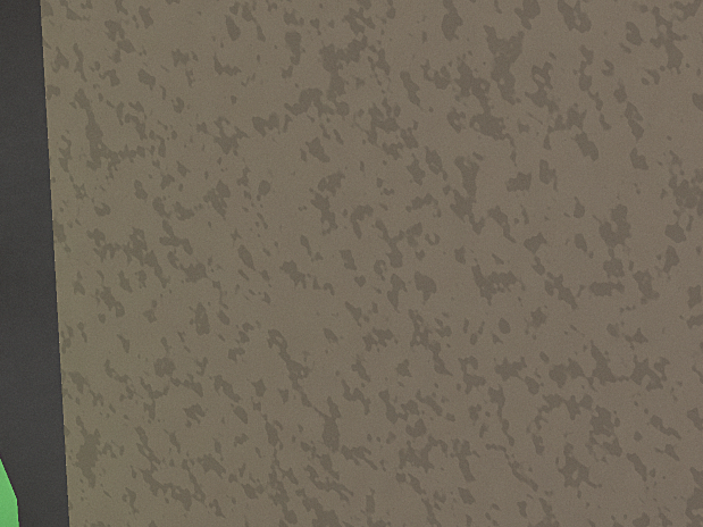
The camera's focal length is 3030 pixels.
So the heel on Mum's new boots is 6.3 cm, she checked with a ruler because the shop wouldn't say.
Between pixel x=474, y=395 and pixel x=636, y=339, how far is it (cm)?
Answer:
My estimate is 2.8 cm.
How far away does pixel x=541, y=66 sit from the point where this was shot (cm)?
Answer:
It's about 32.5 cm away.
